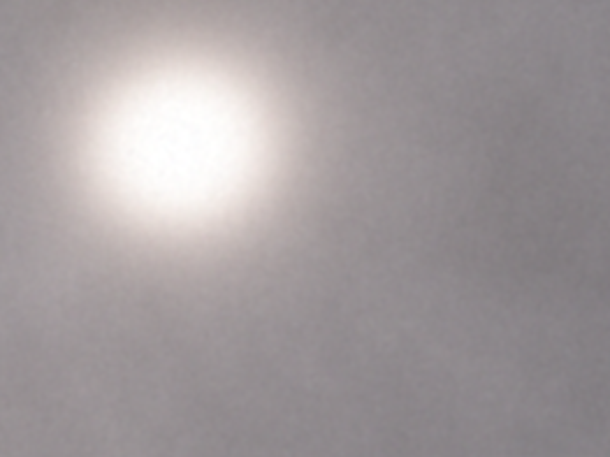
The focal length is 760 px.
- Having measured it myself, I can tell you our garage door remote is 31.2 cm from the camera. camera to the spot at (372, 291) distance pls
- Approximately 26.2 cm
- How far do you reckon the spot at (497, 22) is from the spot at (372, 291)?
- Approximately 10.2 cm
